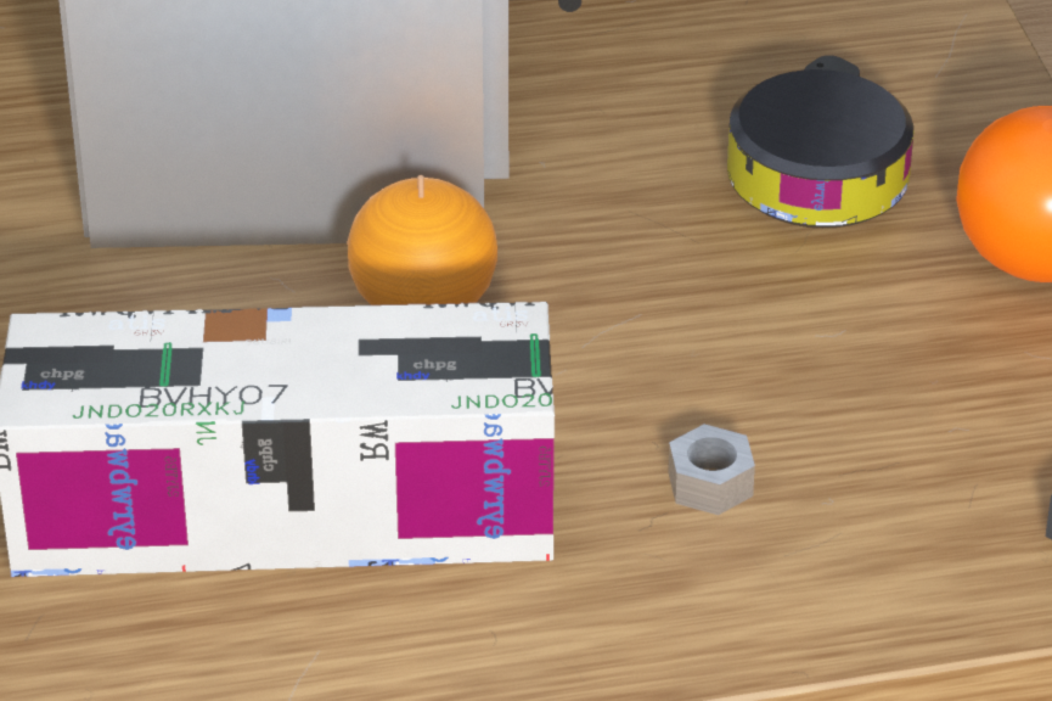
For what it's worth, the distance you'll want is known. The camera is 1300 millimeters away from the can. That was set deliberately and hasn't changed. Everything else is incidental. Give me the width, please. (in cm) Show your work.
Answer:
Depth = 130.0 cm (given)
Opposite edges: (729, 144), (911, 153)
Apparent size = sqrt((911 - 729)^2 + (153 - 144)^2) = 182 px
Focal length: about 3050 px
Physical size = depth * apparent size / focal length = 130.0 * 182 / 3050 = 7.8 cm
